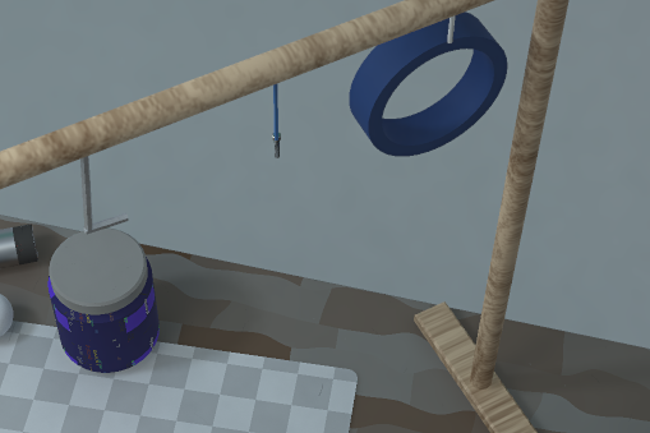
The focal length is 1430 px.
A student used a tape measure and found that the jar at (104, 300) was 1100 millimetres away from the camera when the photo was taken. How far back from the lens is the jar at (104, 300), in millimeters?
1100 millimetres
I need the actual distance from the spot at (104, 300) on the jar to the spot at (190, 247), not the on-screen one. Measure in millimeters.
1229 millimetres
